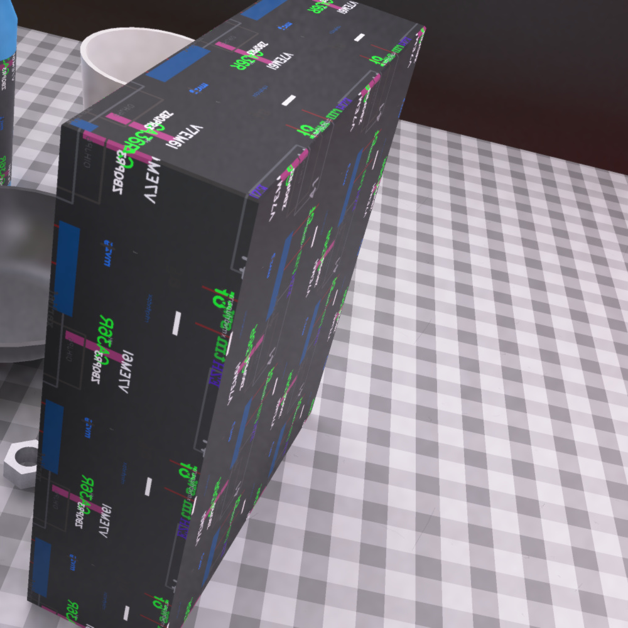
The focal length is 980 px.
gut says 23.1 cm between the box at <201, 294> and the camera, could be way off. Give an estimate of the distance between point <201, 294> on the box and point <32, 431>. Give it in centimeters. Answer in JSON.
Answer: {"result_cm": 22.2}
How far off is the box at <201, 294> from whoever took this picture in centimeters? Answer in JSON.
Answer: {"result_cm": 28.2}
